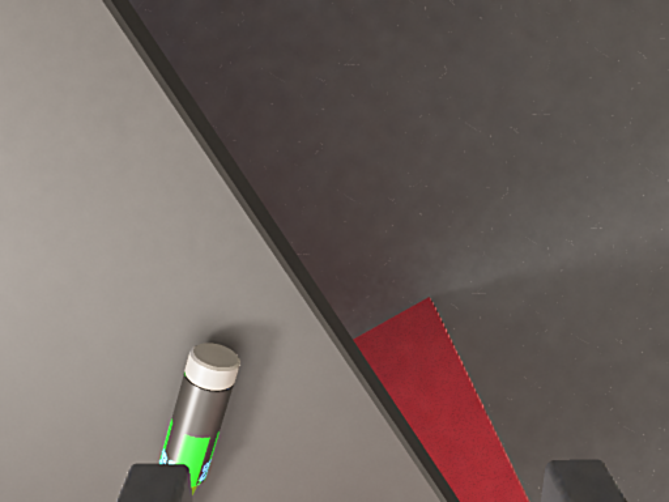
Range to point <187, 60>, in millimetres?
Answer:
The distance between the lens and point <187, 60> is 906 mm.
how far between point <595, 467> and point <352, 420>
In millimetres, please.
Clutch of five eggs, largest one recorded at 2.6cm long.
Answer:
Point <595, 467> and point <352, 420> are 138 mm apart.
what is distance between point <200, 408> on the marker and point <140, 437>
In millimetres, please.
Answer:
The straight-line distance between point <200, 408> on the marker and point <140, 437> is 42 mm.
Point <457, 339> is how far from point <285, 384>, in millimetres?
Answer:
Going straight from point <285, 384> to point <457, 339> covers 840 mm.
